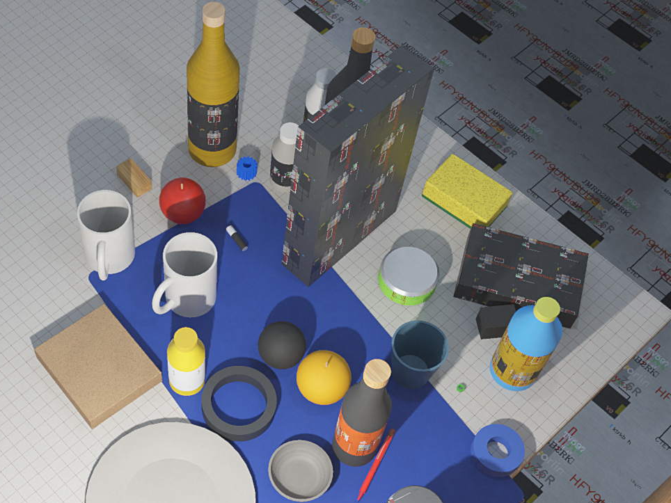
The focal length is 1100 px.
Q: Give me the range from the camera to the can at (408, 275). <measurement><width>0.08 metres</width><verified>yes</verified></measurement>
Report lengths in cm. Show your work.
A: Physical span ≈ 8.0 cm (given)
Opposite edges: (381, 265), (436, 285)
Apparent span = sqrt((436 - 381)^2 + (285 - 265)^2) = 59 px
Distance = focal length * physical span / apparent span = 1100 * 8.0 / 59 = 149.2 cm
